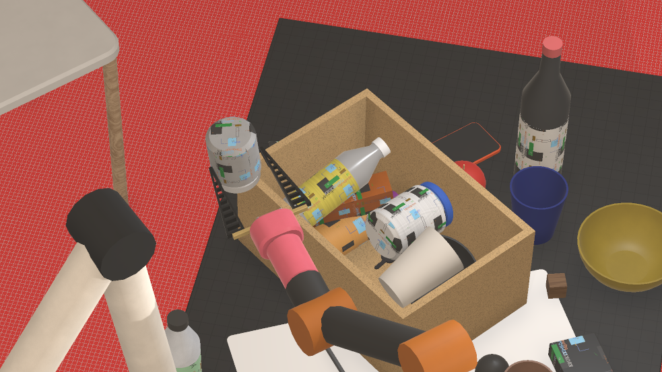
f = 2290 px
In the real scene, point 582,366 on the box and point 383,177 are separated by 1.4 feet, point to point.
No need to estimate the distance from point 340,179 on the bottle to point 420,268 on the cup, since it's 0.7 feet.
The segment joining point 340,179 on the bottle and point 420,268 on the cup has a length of 0.7 feet.
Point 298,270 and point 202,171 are 5.8 feet apart.
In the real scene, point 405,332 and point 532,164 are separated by 2.6 feet, point to point.
